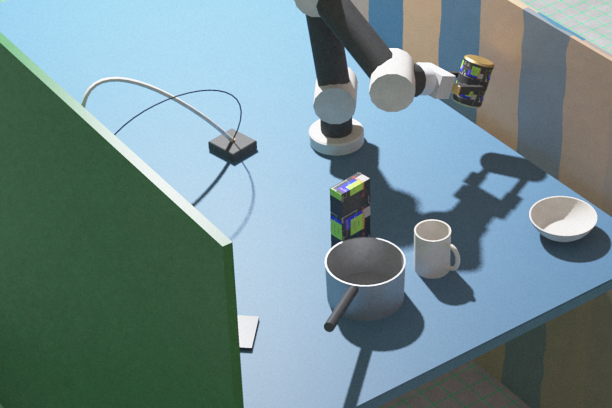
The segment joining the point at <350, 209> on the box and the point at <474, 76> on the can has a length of 1.7 feet.
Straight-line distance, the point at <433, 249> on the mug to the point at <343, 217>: 0.7 feet.
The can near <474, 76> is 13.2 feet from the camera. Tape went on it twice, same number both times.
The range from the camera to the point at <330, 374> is 11.3 feet.
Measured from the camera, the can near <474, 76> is 13.2 feet away.
